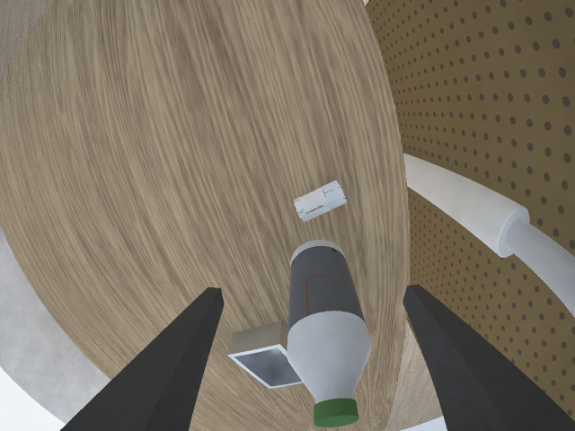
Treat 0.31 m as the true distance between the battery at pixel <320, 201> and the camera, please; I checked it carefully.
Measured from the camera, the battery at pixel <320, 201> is 0.31 m away.
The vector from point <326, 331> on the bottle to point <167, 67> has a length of 0.4 m.
